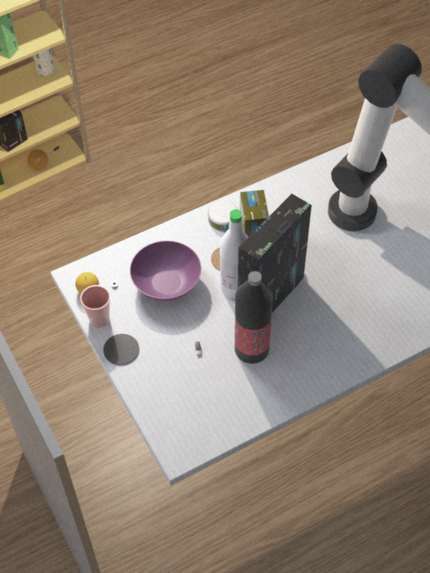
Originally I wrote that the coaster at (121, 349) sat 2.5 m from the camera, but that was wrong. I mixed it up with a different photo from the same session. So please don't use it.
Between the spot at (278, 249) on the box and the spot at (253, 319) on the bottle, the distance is 0.18 m.
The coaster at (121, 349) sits 2.46 m from the camera.
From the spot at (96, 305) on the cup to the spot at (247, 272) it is 0.43 m.
